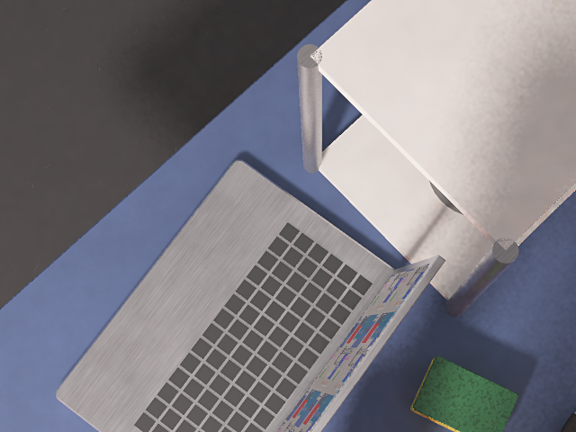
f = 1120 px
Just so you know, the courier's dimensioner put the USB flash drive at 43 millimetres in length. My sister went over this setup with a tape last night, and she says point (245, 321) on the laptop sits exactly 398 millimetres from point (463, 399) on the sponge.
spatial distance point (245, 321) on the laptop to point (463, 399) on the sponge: 398 millimetres
